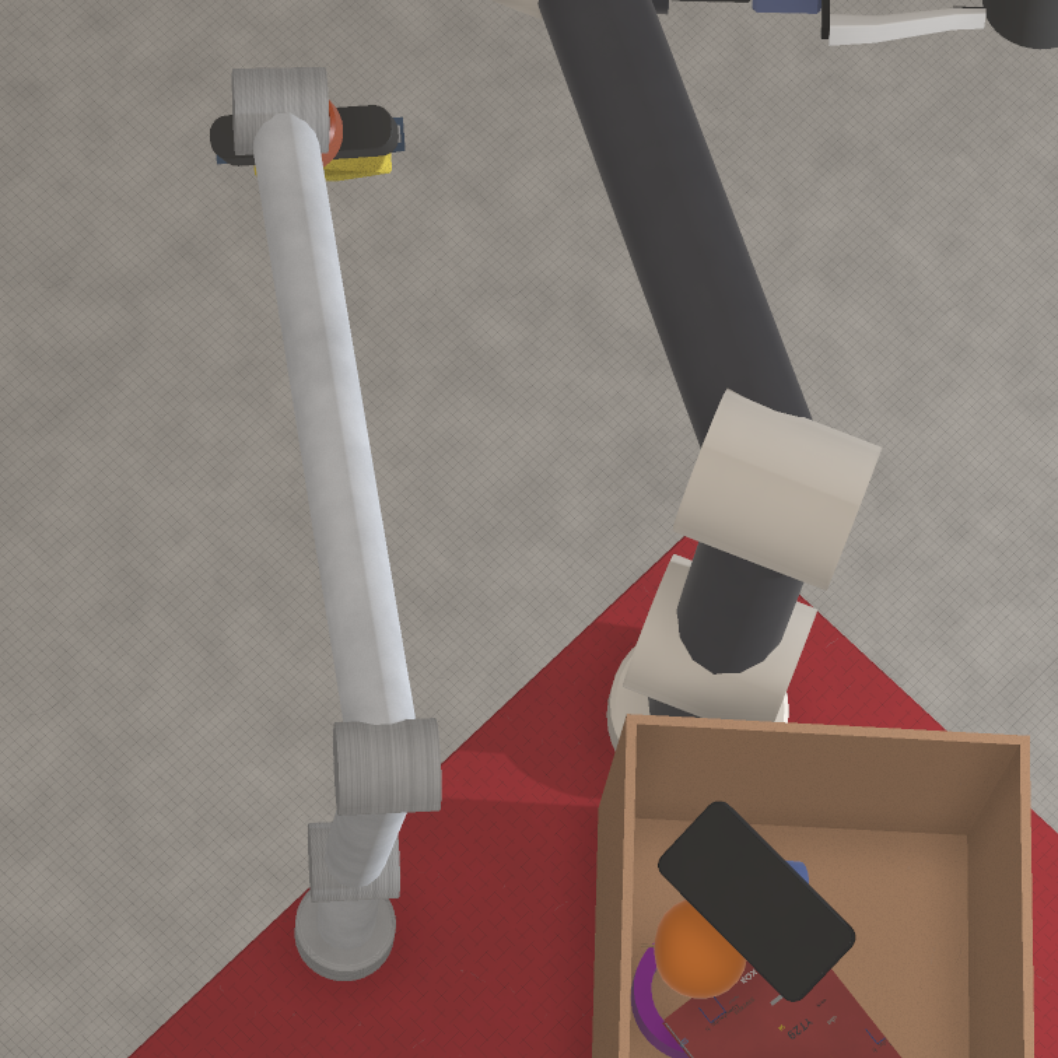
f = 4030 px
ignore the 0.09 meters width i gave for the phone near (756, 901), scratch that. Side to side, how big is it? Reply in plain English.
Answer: For the phone near (756, 901), the width is 0.07 meters.
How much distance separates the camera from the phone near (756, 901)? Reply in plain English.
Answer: The phone near (756, 901) sits 2.97 meters from the camera.
